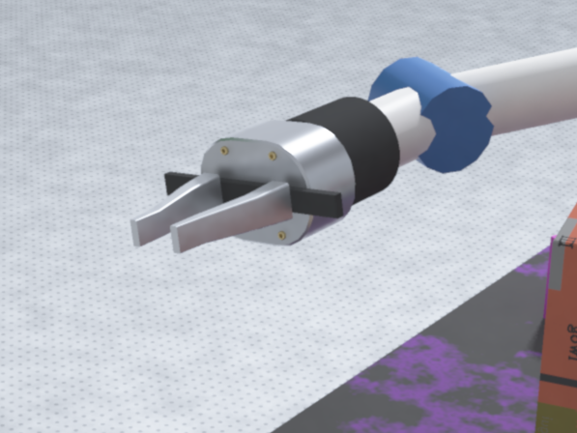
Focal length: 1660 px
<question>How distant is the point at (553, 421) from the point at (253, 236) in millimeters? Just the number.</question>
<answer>190</answer>
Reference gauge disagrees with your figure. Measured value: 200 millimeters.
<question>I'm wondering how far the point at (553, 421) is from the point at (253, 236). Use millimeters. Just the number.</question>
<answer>200</answer>
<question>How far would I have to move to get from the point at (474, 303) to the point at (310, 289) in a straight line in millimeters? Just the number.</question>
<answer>1689</answer>
